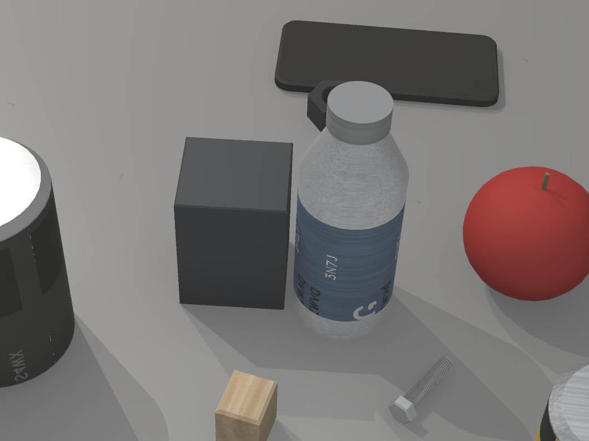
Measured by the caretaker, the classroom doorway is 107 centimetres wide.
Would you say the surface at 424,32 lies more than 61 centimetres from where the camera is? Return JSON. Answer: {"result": true}
